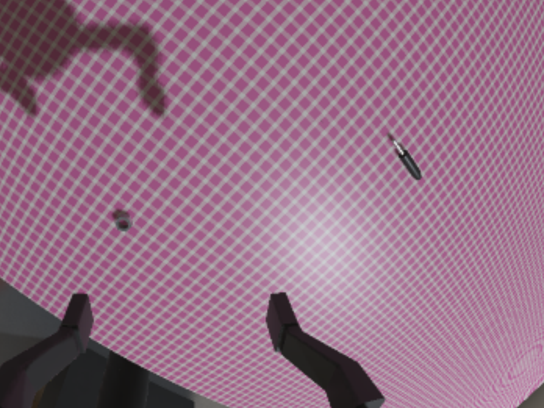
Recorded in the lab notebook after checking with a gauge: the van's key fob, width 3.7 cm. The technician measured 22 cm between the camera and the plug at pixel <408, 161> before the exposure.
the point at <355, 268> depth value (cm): 25.7
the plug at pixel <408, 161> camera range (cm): 22
